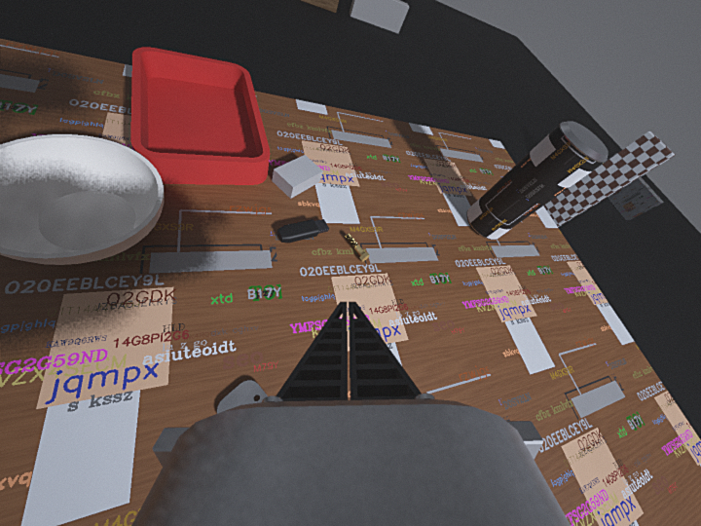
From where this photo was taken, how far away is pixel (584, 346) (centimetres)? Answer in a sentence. The distance from the camera to pixel (584, 346) is 31 centimetres.
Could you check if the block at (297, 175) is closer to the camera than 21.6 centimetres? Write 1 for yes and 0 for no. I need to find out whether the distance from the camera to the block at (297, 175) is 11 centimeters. 0
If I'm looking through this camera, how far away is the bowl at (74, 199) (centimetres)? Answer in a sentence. In camera coordinates, the bowl at (74, 199) has a depth of 19.4 centimetres.
